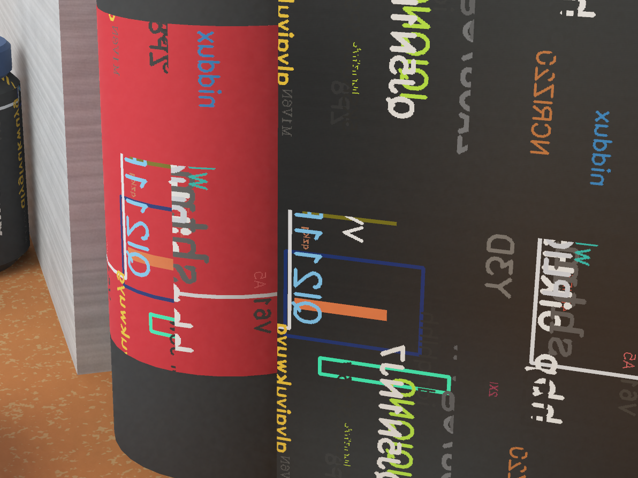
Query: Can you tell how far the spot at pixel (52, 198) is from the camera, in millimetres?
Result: Roughly 556 mm.
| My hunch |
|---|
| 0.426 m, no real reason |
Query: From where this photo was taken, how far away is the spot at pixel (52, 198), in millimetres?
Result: Roughly 556 mm.
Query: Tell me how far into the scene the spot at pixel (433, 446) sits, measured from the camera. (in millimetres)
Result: Roughly 303 mm.
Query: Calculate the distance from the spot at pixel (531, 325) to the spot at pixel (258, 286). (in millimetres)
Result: Roughly 149 mm.
